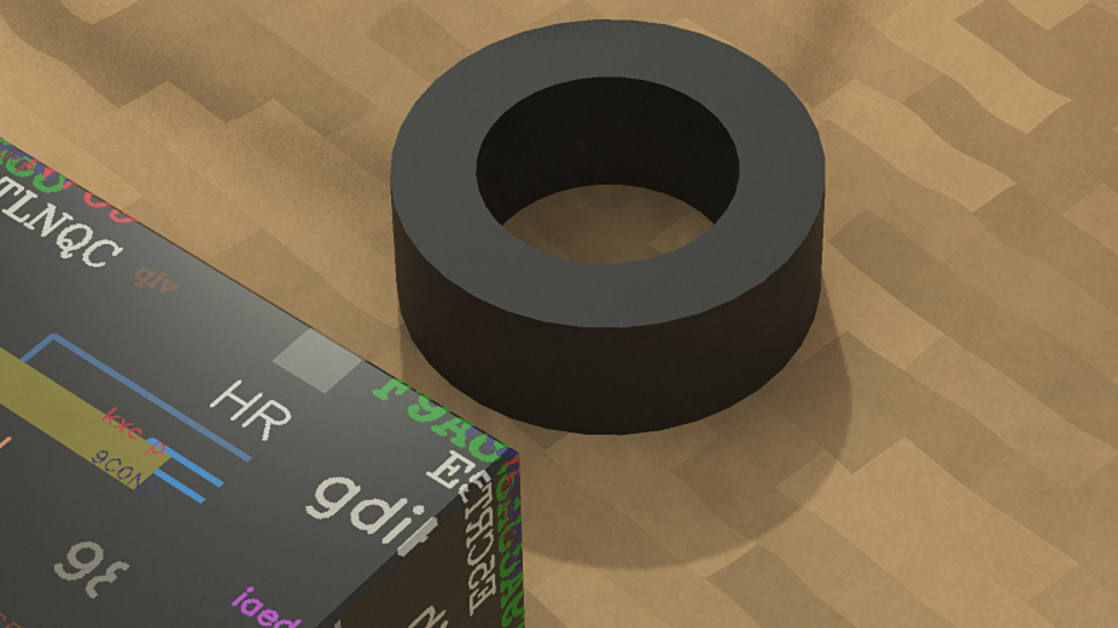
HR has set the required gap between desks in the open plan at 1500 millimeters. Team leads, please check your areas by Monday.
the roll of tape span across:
51 millimeters
